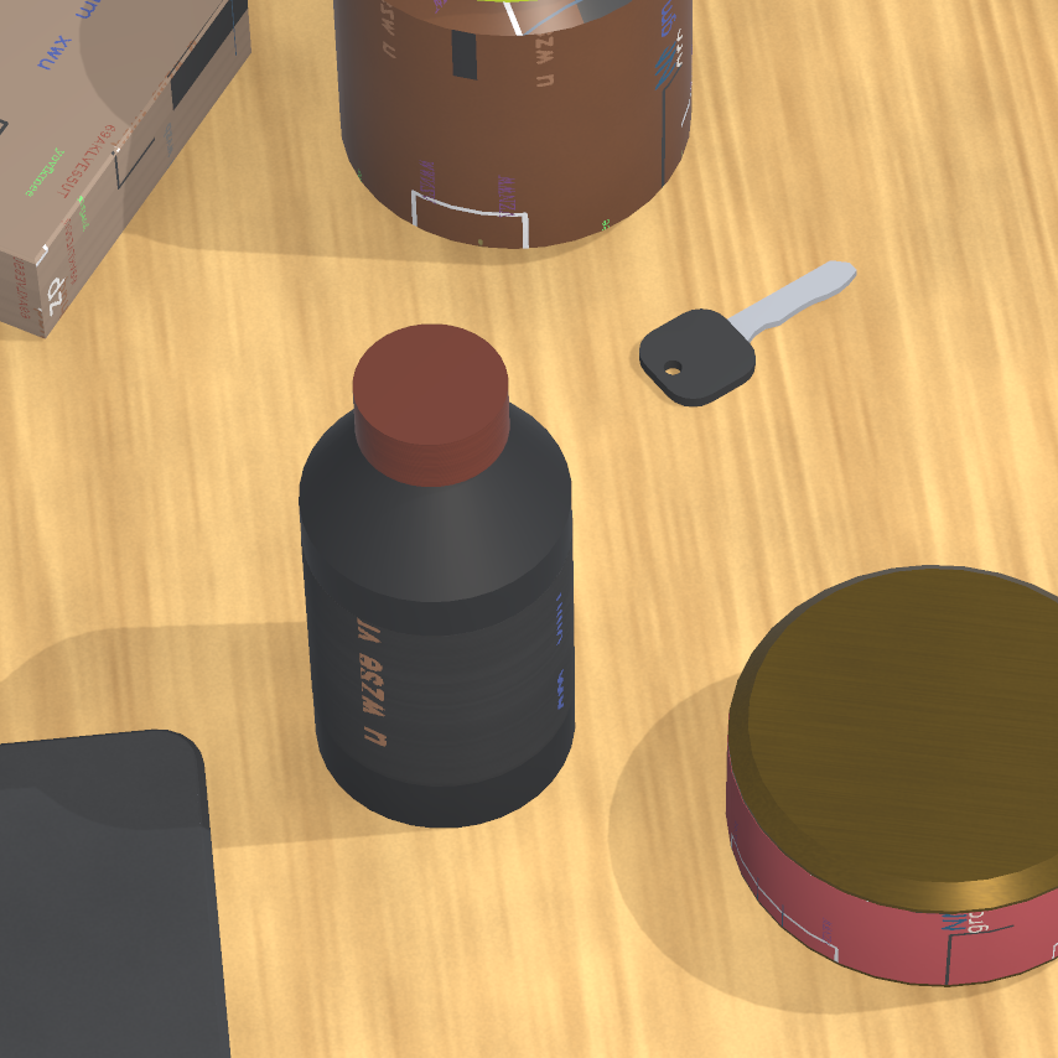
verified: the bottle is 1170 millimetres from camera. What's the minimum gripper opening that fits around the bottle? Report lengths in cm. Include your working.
Depth ≈ 117.0 cm, as given
Opposite edges: (304, 579), (573, 572)
Span in pixels = √((573 − 304)² + (579 − 572)²) = 269 px
Focal length ≈ 5940 px
Real span = depth × span in pixels / focal length = 117.0 × 269 / 5940 = 5.3 cm
